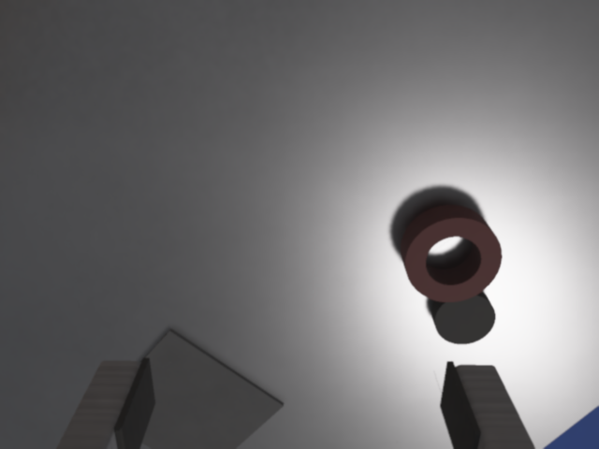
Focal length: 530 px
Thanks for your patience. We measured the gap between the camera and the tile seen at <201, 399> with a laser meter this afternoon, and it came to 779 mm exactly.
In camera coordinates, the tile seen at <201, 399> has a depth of 779 mm.
